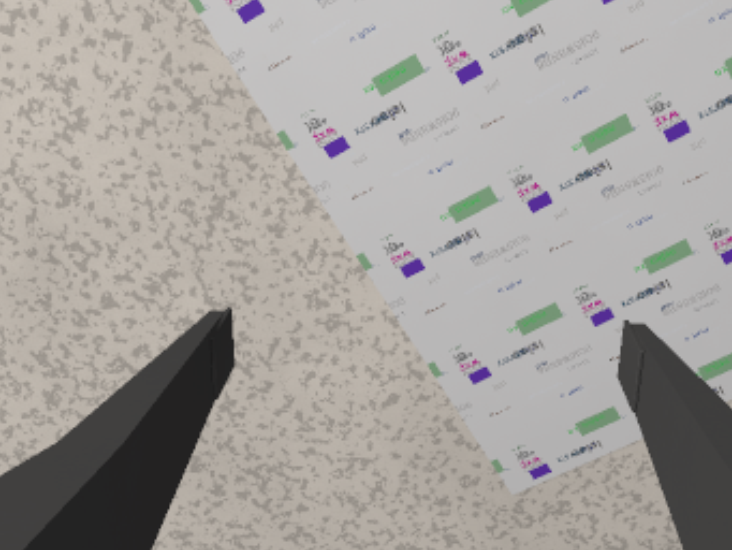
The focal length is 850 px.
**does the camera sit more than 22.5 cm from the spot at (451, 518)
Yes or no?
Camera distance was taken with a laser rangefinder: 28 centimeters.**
yes

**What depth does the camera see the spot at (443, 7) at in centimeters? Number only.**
21.4

